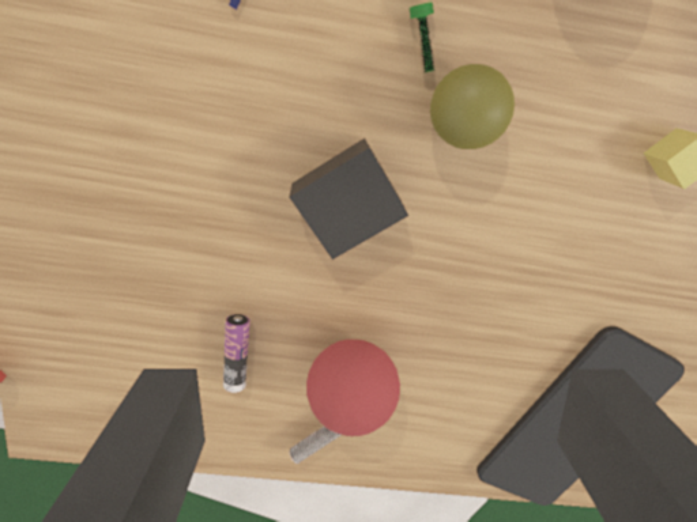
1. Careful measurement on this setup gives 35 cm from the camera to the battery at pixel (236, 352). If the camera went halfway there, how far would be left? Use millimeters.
Going by the figure you gave, it's 175 mm.
